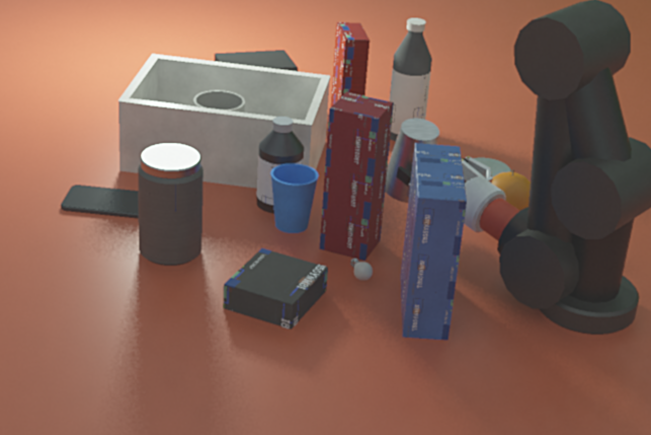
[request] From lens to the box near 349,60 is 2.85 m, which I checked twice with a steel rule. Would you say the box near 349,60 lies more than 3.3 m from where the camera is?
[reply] No
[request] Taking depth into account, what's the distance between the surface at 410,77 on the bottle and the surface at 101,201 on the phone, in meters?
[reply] It comes to 0.74 m.
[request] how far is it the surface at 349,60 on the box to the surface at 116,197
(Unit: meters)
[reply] Straight line: 0.63 m.
